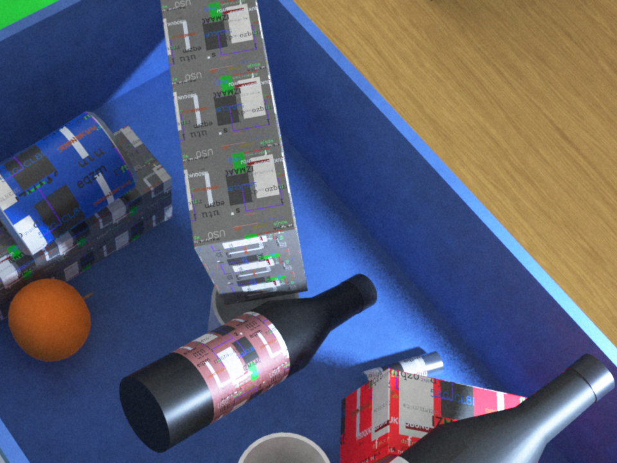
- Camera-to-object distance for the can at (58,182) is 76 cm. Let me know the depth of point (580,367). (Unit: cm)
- 68.6 cm
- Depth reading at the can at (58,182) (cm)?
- 76 cm
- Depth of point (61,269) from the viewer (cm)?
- 85.3 cm
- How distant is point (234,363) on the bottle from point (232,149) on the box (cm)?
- 15.6 cm
